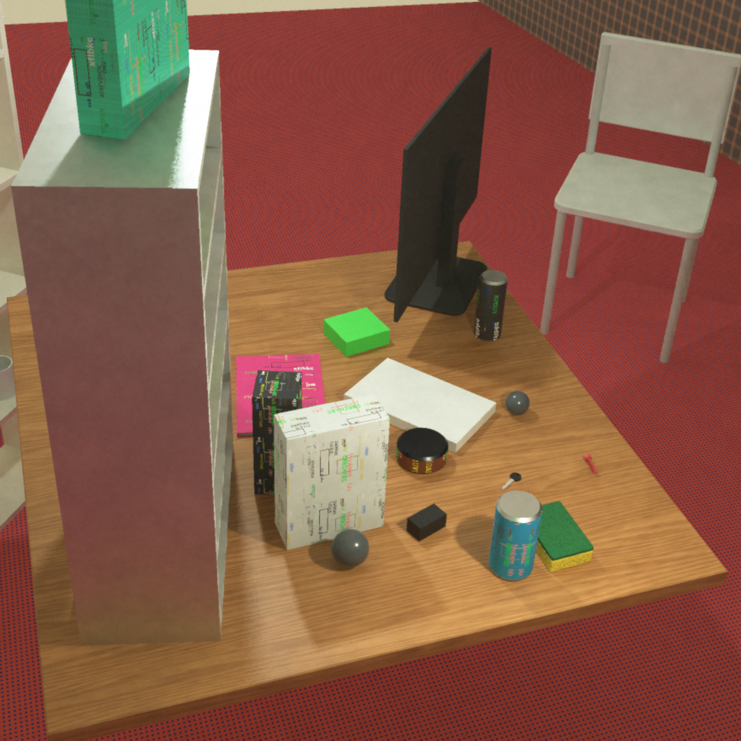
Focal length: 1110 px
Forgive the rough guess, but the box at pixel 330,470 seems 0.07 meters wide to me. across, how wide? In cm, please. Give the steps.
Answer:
Distance from the camera: about 162.0 cm
Edge pixels: (275, 473), (386, 471)
Size in the image = sqrt((386 - 275)^2 + (473 - 471)^2) = 111 px
Physical size = distance from the camera * size in the image / focal length = 162.0 * 111 / 1110 = 16.2 cm
